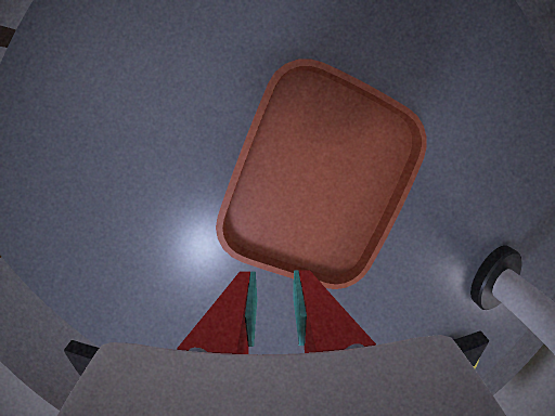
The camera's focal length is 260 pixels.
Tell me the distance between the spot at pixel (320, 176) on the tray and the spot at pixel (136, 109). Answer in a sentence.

My estimate is 16.3 cm.

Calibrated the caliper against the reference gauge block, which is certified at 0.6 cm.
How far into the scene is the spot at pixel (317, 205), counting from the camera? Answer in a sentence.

The depth is 20.9 cm.

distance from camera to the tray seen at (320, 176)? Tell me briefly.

Close to 20.2 cm.

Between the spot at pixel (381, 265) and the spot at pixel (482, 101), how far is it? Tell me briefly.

Close to 20.4 cm.

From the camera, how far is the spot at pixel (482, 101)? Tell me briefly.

Close to 18.8 cm.

